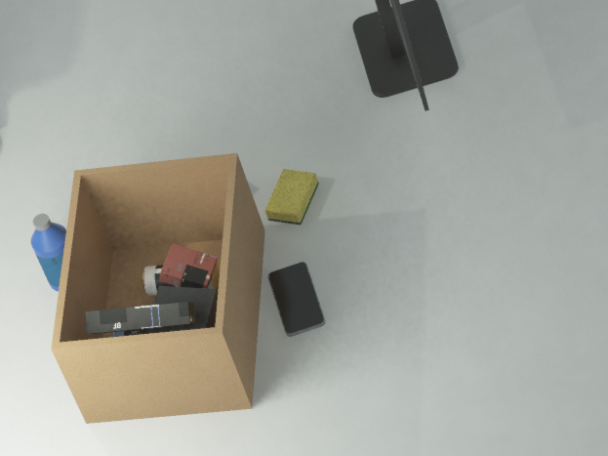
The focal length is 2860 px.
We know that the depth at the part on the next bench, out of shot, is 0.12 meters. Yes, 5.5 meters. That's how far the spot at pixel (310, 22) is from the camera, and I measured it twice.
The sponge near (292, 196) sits 5.19 meters from the camera.
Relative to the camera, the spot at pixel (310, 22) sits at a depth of 5.5 meters.
